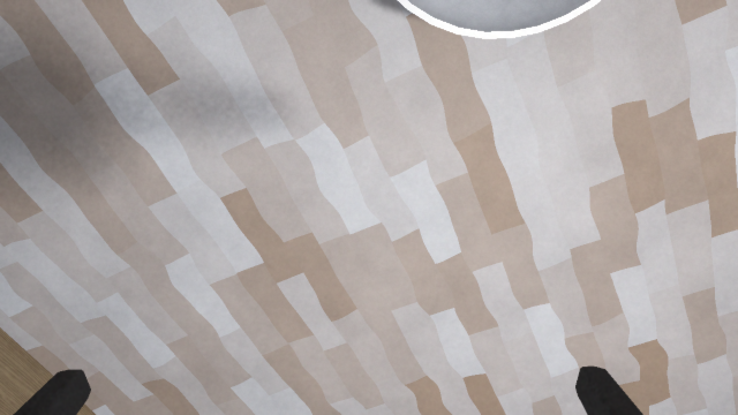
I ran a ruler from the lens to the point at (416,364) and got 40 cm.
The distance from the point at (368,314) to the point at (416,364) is 7 cm.
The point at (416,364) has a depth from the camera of 40 cm.
